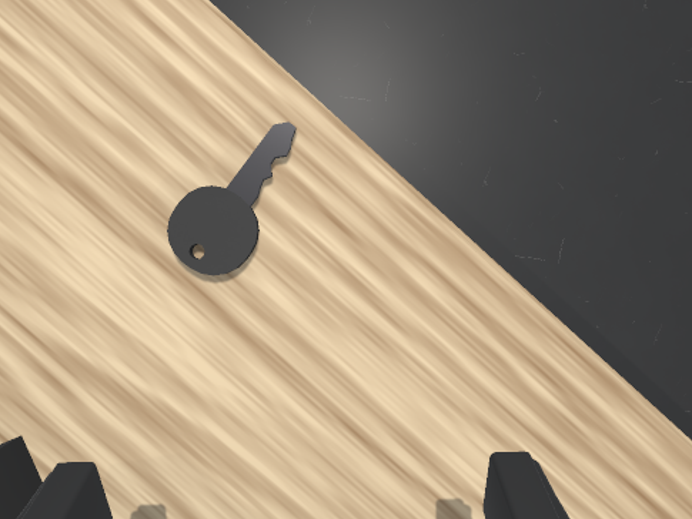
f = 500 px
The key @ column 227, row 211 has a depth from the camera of 13 centimeters.
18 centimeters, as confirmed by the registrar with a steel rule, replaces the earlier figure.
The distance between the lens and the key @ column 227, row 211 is 18 centimeters.
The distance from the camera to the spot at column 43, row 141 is 18 centimeters.
